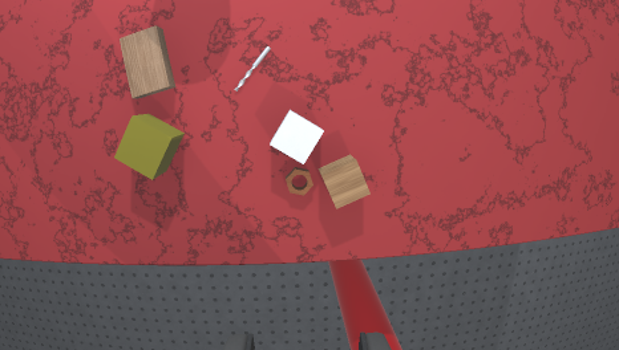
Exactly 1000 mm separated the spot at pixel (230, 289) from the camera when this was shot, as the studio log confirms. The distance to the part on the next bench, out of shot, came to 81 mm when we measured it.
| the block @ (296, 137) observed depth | 263 mm. |
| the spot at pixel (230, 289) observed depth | 1000 mm. |
